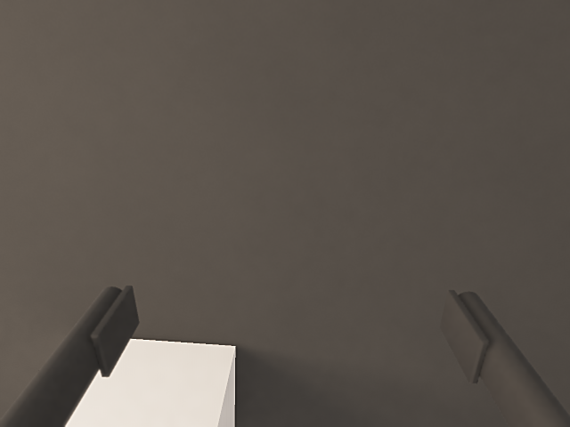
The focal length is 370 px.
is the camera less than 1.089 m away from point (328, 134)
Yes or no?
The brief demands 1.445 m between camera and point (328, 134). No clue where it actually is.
yes
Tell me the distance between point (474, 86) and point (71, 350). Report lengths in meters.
My estimate is 0.164 m.
